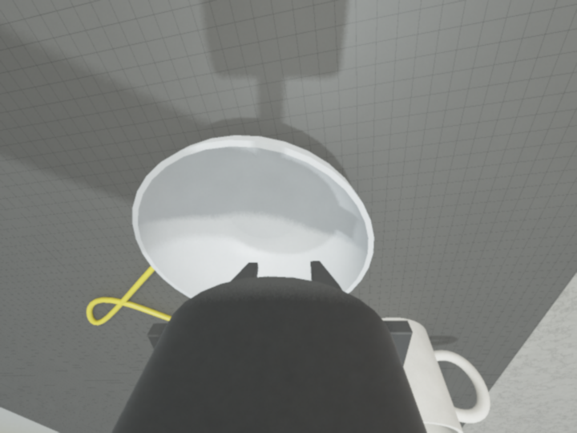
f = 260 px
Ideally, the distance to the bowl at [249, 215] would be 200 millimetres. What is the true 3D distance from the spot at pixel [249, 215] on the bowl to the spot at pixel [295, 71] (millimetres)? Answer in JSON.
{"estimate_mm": 105}
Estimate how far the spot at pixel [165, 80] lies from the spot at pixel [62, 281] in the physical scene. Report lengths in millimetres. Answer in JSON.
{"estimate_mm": 261}
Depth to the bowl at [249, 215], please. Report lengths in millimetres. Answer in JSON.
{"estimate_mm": 205}
